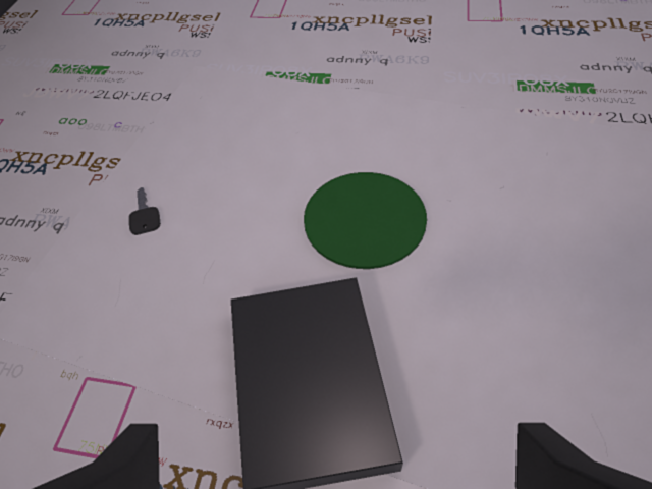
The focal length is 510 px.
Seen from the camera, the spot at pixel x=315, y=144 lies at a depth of 19.1 inches.
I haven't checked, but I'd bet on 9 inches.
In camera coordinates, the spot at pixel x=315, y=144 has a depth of 19.1 inches.
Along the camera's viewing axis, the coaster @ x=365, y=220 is 16.6 inches out.
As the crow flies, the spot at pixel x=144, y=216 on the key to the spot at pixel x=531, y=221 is 12.7 inches.
